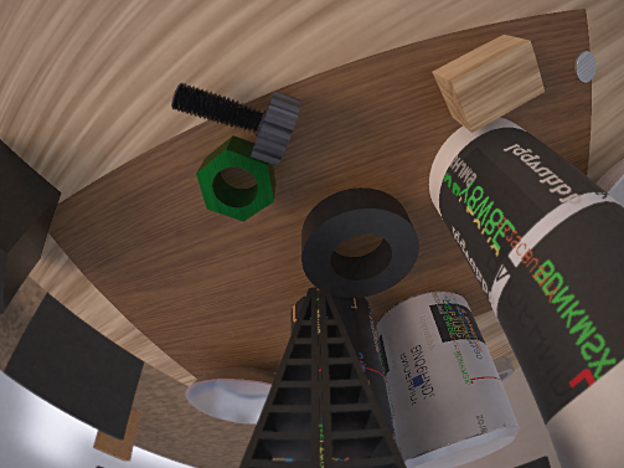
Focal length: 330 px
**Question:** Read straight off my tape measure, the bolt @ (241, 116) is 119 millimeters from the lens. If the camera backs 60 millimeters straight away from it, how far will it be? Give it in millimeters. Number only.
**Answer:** 179

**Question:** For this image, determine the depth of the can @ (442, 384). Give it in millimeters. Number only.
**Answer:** 157

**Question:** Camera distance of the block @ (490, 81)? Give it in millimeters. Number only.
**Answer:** 108

